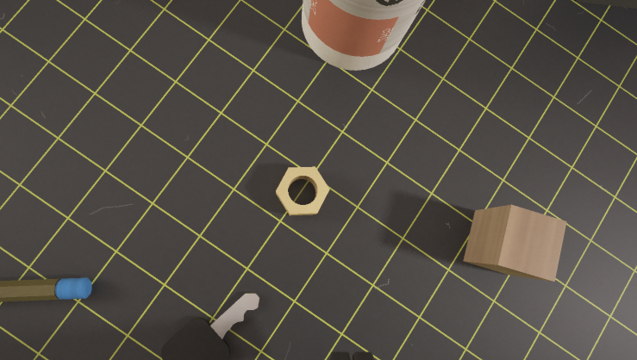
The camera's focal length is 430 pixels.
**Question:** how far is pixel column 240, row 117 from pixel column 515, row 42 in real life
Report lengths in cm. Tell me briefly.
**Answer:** About 13.5cm, straight-line.

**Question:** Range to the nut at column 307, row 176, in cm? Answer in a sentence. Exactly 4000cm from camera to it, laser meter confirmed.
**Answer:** About 17.8cm, going by the photo. Is 4000cm a typo?

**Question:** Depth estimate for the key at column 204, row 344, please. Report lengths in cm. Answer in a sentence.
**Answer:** The camera is 17.2cm from the key at column 204, row 344.

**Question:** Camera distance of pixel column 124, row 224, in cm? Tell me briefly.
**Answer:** Roughly 17.9cm.

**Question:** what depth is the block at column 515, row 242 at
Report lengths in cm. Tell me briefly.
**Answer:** 16.1cm, roughly.

